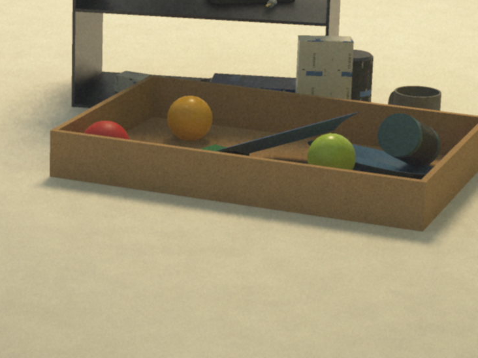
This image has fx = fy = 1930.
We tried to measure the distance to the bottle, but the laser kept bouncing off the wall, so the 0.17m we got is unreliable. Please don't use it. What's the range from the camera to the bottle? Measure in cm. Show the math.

True size ≈ 6.6 cm
Edges: (399, 159), (418, 120)
Apparent size = √((418 - 399)² + (159 - 120)²) = 43 px
Distance = focal length × true size / apparent size = 1930 × 6.6 / 43 = 296.2 cm
